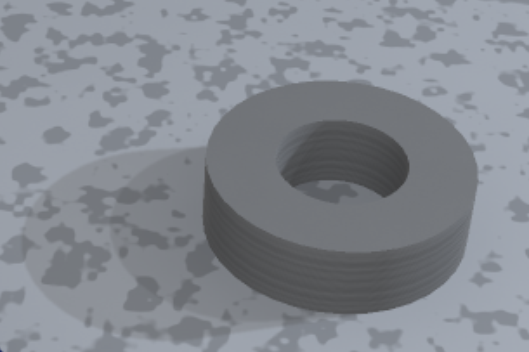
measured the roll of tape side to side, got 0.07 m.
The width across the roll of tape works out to 0.07 m.
